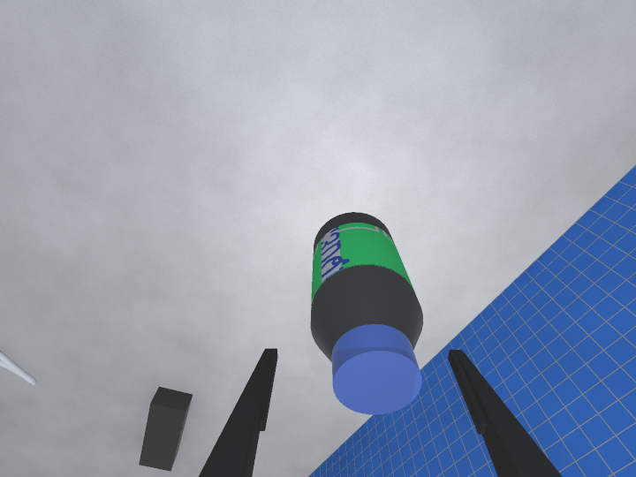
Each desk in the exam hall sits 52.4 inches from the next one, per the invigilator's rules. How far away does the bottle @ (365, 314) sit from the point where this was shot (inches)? About 5 inches.
